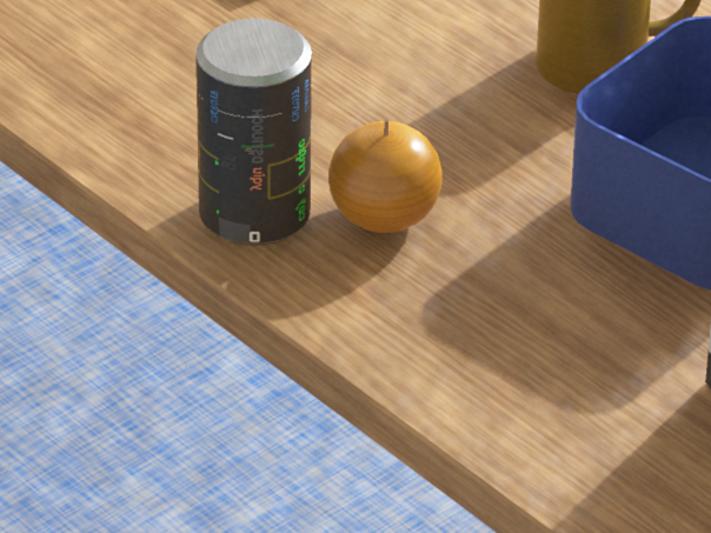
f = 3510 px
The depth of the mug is 2.15 m.
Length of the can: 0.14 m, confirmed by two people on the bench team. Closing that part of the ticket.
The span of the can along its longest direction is 0.14 m.
